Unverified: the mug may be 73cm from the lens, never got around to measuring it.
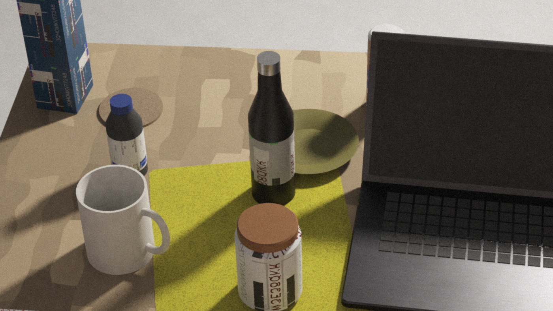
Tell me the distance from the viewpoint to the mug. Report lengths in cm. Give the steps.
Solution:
Physical size: about 14.0 cm
Endpoints: (114, 164), (133, 271)
Size in the image = sqrt((133 - 114)^2 + (271 - 164)^2) = 109 px
Focal length: about 1300 px
Depth = focal length * physical size / size in the image = 1300 * 14.0 / 109 = 167.0 cm
